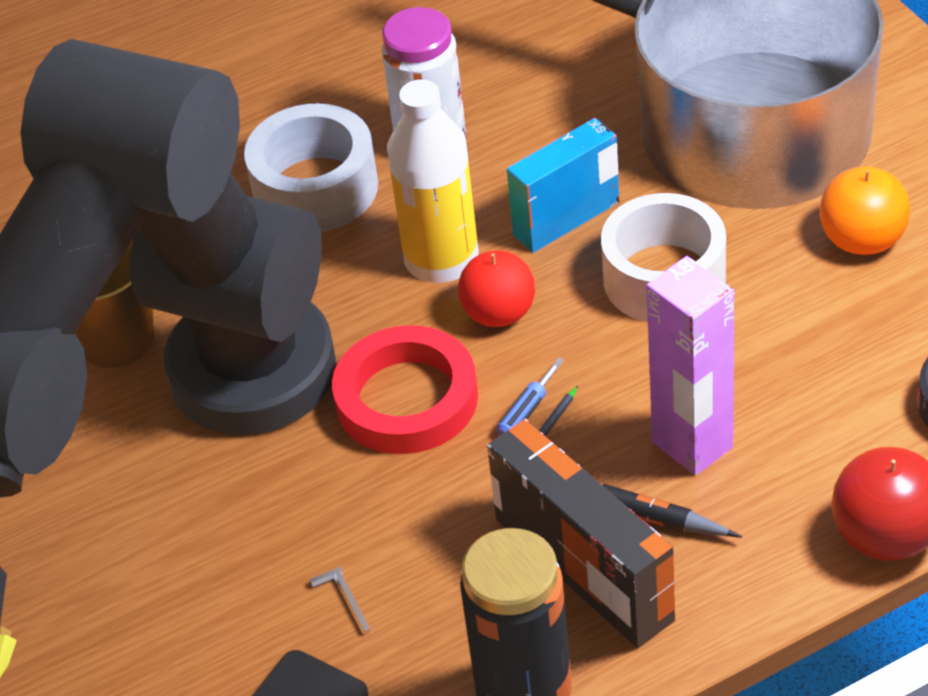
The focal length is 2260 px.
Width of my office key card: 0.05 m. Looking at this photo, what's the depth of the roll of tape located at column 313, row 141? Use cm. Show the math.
Physical span: about 10.5 cm
Edge pixels: (249, 178), (373, 158)
Apparent span = sqrt((373 - 249)^2 + (178 - 158)^2) = 126 px
Distance from the camera = focal length * physical span / apparent span = 2260 * 10.5 / 126 = 188.3 cm
